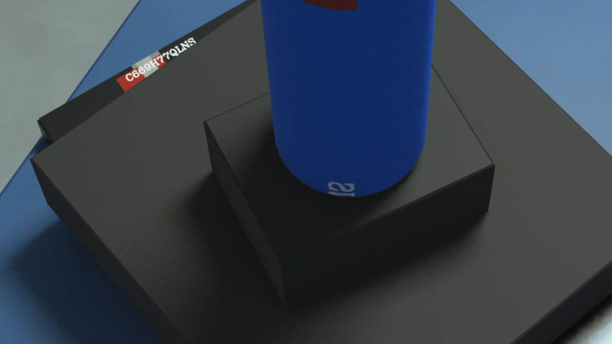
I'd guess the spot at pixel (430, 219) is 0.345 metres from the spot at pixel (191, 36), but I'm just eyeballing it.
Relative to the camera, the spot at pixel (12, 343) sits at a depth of 0.643 metres.
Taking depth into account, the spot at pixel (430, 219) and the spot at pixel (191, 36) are 0.159 metres apart.
